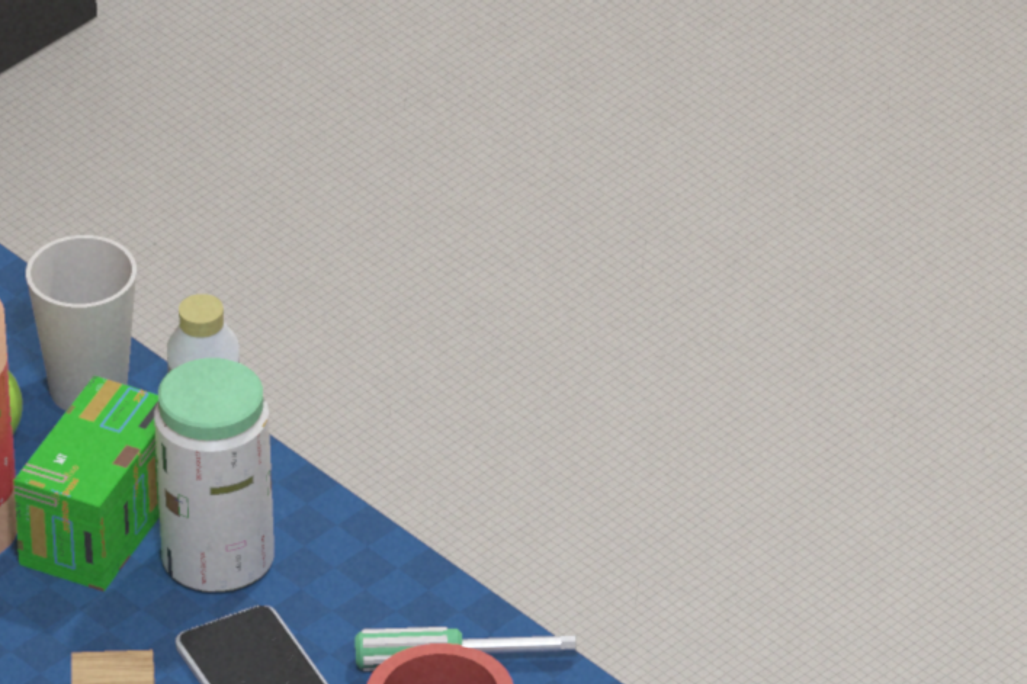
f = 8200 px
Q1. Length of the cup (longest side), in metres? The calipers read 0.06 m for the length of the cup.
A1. 0.06 m

